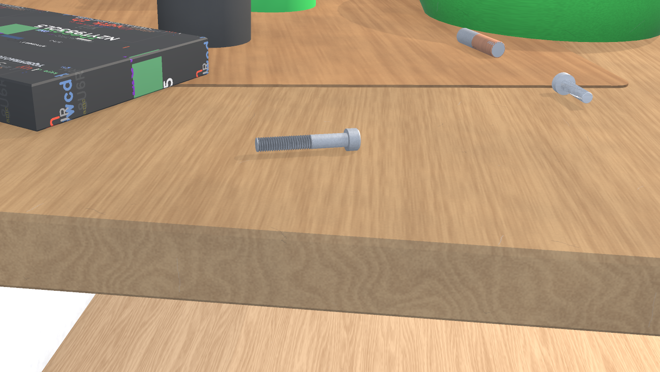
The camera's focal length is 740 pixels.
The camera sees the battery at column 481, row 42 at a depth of 18.8 in.
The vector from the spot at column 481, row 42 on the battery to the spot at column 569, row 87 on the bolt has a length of 4 in.
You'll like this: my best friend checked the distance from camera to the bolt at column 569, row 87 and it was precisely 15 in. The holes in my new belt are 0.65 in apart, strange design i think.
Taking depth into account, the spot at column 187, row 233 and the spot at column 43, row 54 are 6.2 in apart.
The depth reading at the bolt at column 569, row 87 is 15 in.
